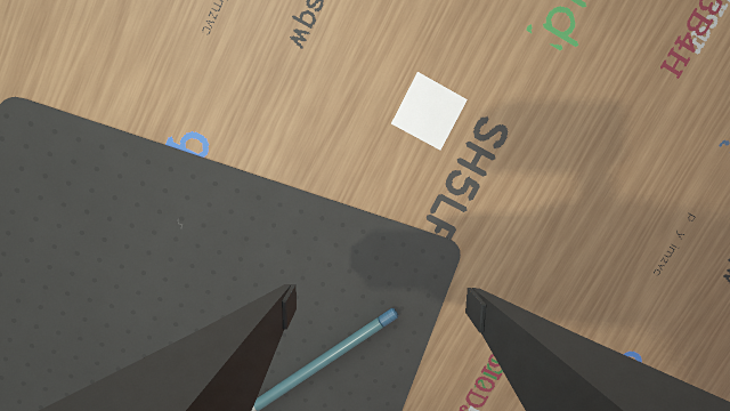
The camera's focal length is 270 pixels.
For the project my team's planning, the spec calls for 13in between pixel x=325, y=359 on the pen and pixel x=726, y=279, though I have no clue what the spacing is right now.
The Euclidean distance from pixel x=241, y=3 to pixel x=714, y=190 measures 13in.
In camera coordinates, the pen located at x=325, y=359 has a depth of 7in.
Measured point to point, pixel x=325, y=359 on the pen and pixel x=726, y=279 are 11in apart.
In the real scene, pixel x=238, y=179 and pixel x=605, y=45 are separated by 9in, point to point.
